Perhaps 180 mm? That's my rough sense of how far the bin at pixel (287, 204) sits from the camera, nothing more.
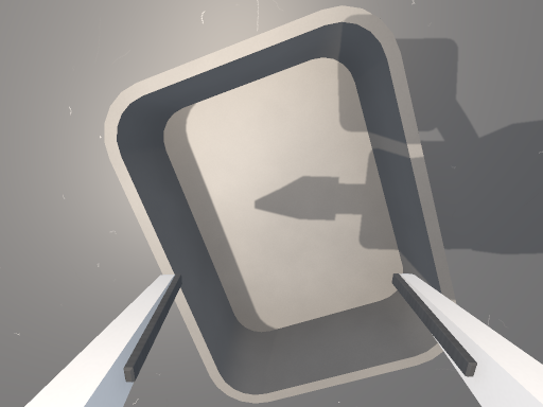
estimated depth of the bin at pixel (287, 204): 179 mm
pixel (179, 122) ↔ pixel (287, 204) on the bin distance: 82 mm
